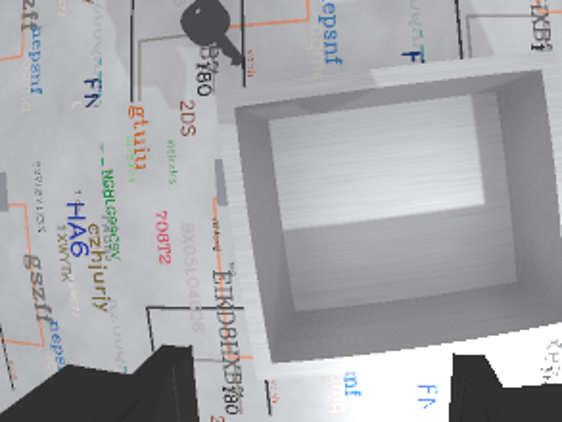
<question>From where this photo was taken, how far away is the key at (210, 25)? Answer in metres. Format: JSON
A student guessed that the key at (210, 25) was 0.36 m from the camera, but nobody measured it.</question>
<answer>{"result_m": 0.278}</answer>
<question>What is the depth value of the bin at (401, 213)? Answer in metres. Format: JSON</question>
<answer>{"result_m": 0.273}</answer>
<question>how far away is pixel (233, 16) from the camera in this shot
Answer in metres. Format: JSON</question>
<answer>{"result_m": 0.279}</answer>
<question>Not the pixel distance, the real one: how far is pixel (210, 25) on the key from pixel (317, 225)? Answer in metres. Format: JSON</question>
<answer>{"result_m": 0.127}</answer>
